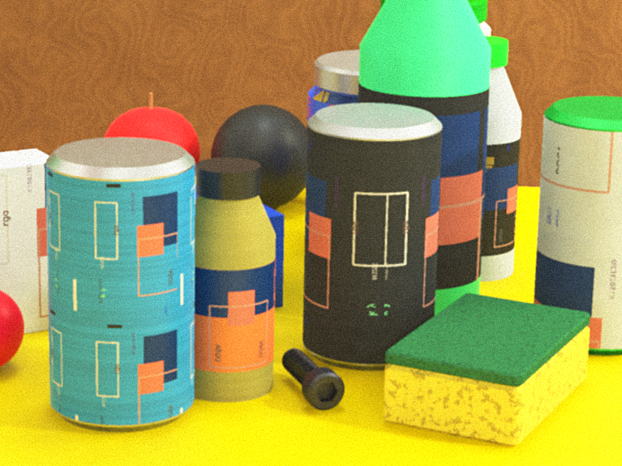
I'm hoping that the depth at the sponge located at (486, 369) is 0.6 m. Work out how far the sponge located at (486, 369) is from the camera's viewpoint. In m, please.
0.836 m.
